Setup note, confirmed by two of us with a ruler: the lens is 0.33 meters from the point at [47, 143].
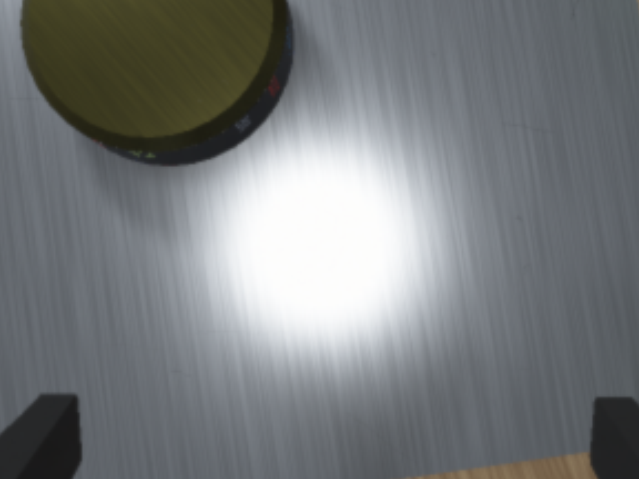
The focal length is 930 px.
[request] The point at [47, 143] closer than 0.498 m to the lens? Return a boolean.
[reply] true
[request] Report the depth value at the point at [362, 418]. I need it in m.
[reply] 0.316
